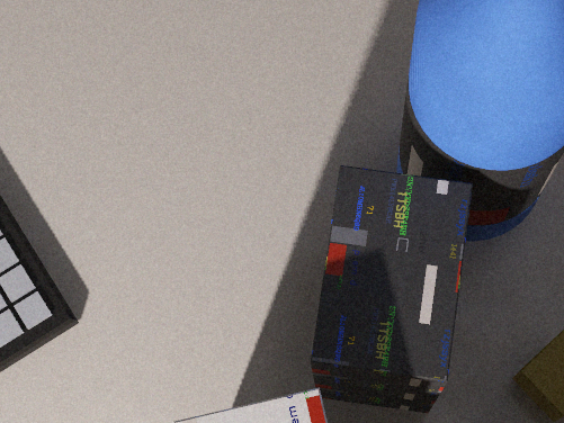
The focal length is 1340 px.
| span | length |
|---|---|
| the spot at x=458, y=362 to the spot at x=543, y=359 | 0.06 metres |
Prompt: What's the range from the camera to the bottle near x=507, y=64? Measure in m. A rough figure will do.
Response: roughly 0.58 metres

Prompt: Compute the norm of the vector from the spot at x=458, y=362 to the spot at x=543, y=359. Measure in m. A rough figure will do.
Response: 0.06 metres

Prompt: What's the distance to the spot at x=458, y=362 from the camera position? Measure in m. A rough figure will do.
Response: roughly 0.83 metres

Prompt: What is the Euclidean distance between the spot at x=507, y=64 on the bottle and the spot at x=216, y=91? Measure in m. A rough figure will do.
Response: roughly 0.33 metres

